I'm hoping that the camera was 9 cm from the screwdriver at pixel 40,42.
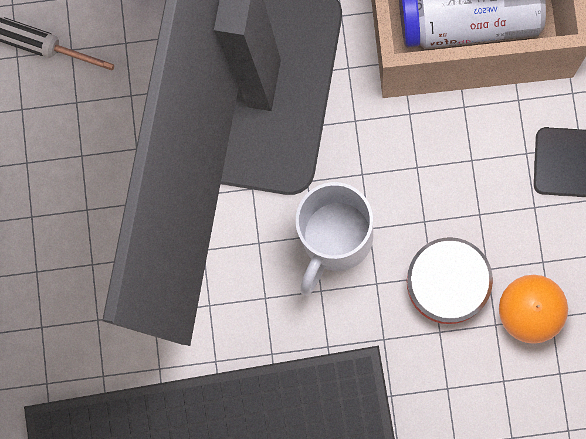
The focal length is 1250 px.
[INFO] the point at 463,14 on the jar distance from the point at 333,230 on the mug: 25 cm
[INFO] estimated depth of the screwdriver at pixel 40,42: 128 cm
